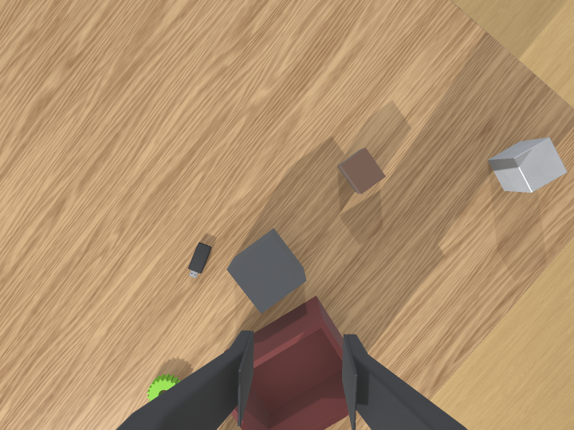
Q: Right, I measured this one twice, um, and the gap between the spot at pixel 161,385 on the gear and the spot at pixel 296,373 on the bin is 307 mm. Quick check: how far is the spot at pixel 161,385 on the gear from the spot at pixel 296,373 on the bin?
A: 307 mm
